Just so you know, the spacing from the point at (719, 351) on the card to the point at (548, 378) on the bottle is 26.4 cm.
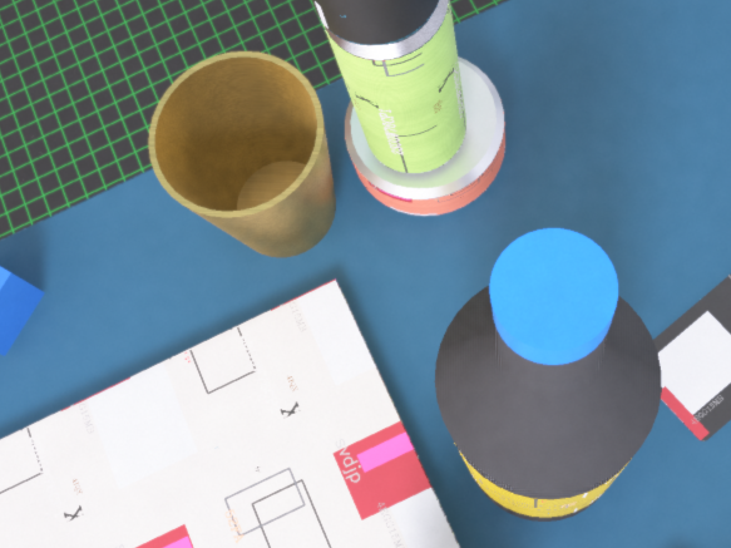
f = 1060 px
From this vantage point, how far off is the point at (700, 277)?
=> 50.5 cm from the camera.
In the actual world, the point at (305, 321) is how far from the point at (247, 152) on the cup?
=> It comes to 9.1 cm.
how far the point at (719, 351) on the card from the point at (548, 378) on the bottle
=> It comes to 26.4 cm.
